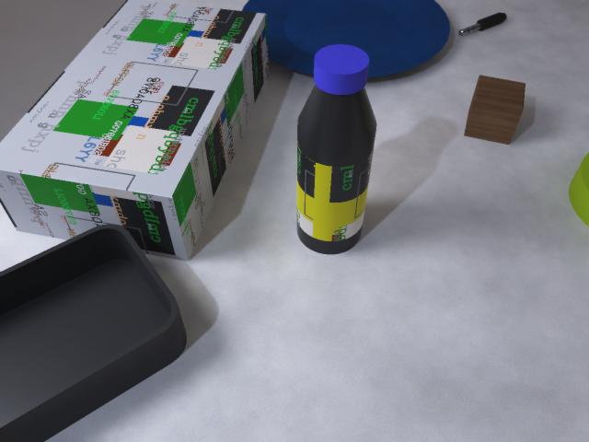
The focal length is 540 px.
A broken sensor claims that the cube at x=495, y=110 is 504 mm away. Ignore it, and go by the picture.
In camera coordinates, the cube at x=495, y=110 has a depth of 444 mm.
